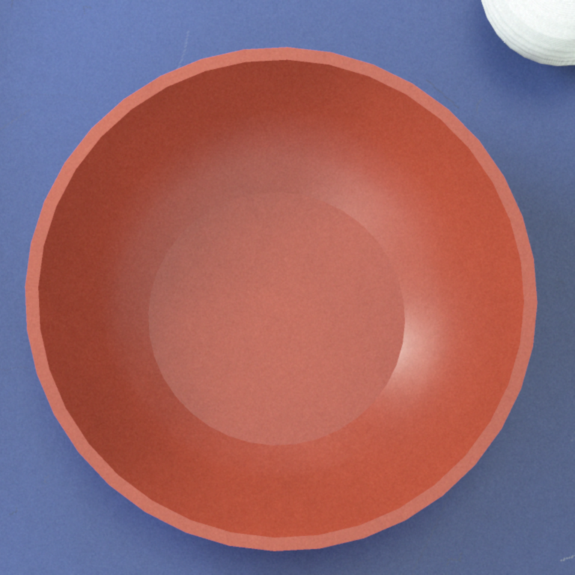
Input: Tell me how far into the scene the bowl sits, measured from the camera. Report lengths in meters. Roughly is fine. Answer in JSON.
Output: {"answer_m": 0.62}
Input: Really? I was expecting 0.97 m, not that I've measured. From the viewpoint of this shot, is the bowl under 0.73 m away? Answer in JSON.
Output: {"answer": true}
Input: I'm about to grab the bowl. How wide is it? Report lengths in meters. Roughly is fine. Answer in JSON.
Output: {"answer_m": 0.12}
